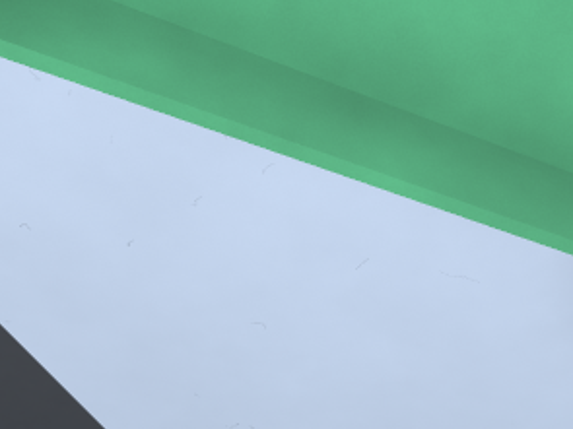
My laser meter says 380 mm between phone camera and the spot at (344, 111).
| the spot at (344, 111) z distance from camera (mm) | 380 |
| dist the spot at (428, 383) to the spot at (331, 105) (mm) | 210 |
